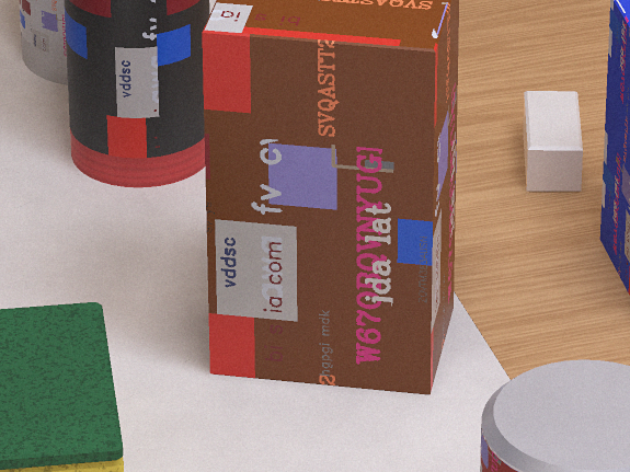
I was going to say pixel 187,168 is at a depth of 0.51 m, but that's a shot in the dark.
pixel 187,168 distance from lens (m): 1.53
